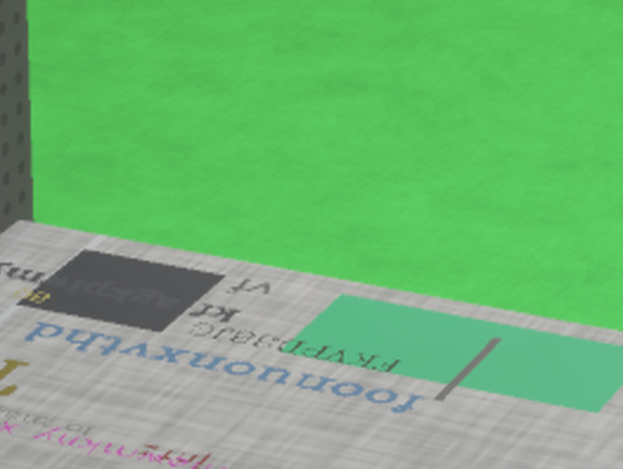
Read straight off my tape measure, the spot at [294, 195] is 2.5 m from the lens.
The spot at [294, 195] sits 2.5 m from the camera.
